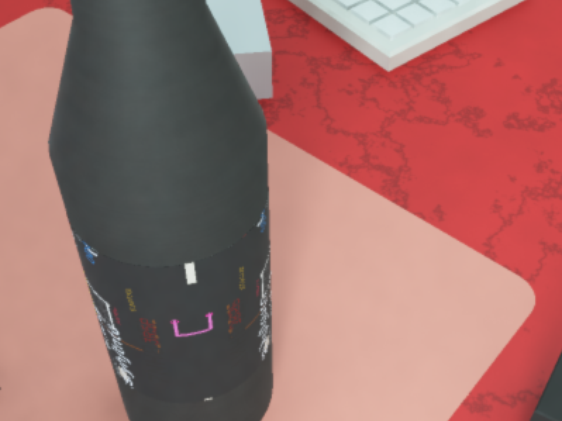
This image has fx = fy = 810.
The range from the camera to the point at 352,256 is 0.375 metres.
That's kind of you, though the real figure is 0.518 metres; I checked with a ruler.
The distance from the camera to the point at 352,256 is 0.518 metres.
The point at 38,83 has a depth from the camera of 0.636 metres.
